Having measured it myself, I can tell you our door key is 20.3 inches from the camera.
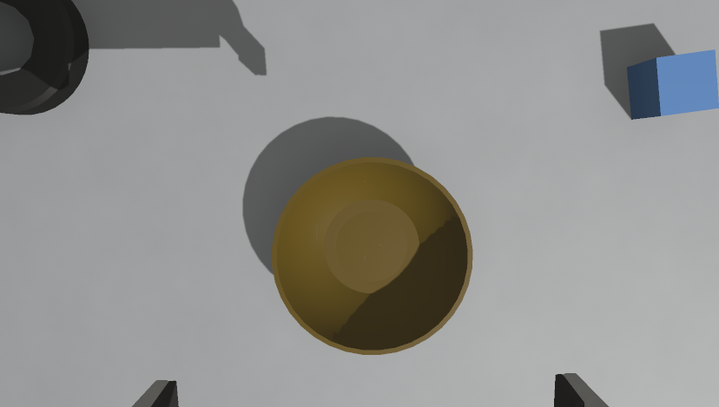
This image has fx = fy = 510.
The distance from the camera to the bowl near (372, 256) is 13.4 inches.
